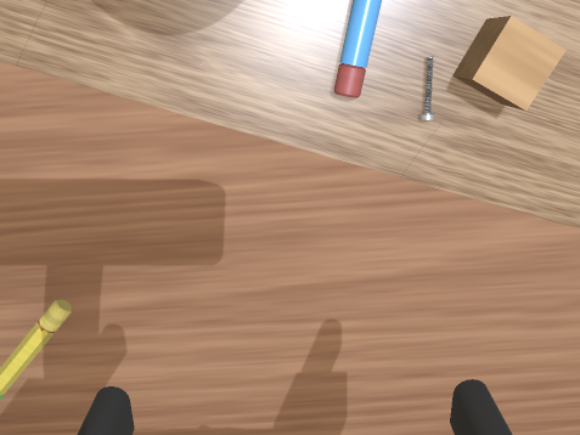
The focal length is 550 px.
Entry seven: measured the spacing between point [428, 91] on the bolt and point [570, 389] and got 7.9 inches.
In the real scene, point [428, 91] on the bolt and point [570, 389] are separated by 7.9 inches, point to point.
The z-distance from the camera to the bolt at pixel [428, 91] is 10.7 inches.
